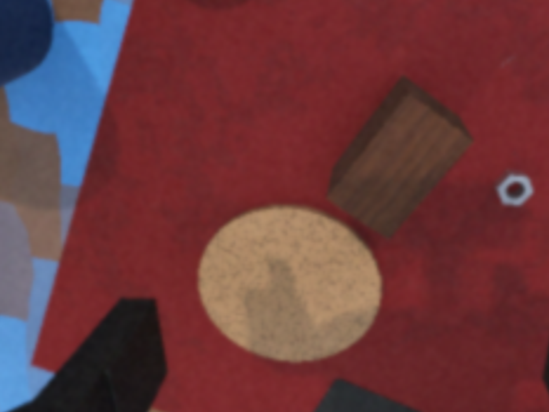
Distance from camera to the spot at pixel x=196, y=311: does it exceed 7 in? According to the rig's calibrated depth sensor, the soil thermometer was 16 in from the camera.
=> Yes
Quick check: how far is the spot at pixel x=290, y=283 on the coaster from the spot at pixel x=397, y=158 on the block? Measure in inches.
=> Roughly 3.6 in
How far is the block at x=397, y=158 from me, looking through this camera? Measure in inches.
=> Roughly 6.7 in
